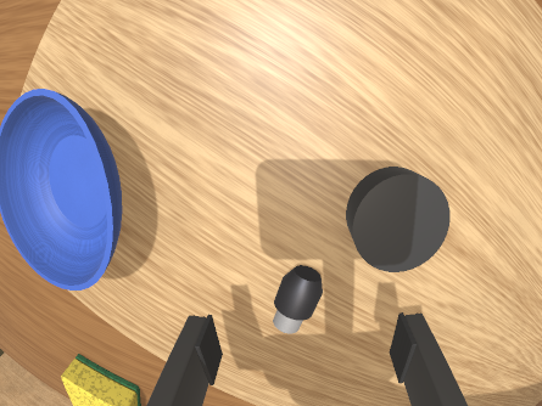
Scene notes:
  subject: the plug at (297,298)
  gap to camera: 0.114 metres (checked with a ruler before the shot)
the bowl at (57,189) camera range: 0.131 metres
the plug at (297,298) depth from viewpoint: 0.114 metres
